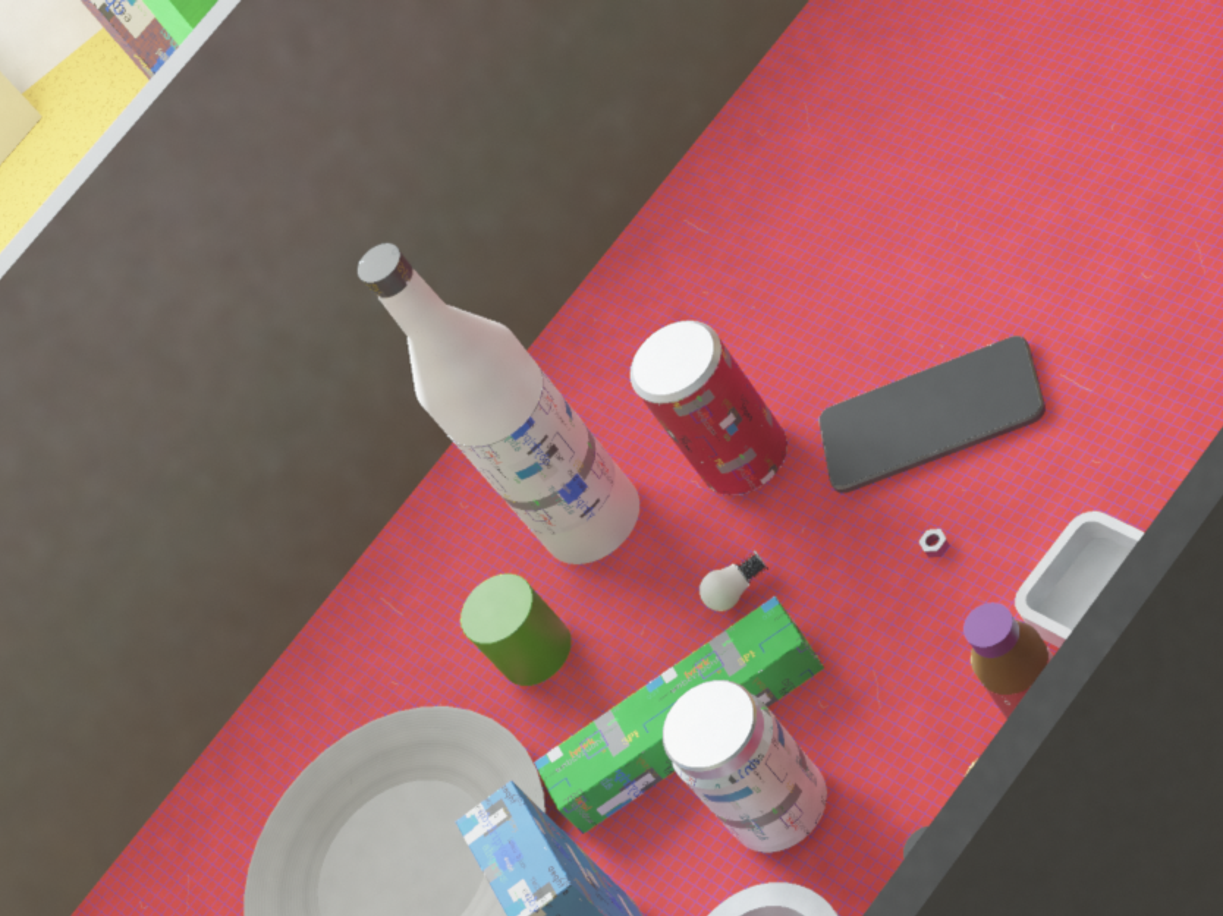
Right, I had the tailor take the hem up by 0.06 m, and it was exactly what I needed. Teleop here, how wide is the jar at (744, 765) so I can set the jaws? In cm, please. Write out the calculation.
Depth ≈ 160.6 cm
Endpoints: (704, 802), (784, 729)
Size in the image = √((784 - 704)² + (802 - 729)²) = 108 px
Focal length ≈ 2660 px
Physical size = depth · size in the image / focal length = 160.6 · 108 / 2660 = 6.5 cm
